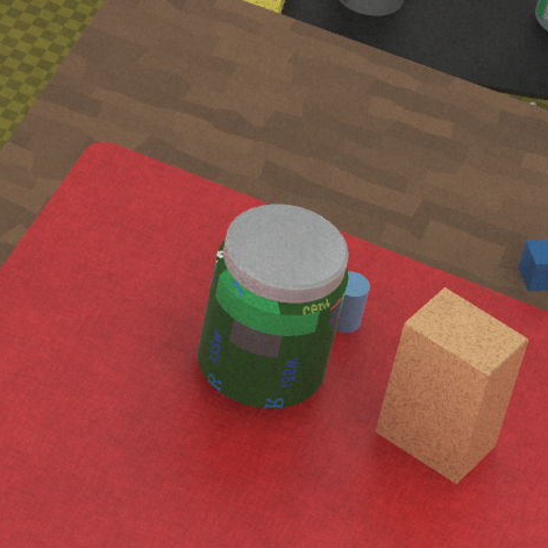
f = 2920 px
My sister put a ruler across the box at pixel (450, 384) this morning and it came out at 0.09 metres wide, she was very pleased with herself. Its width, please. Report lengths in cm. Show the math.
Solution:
Real size = 9.0 cm, as given
There's nothing to calculate: the width is 9.0 cm.
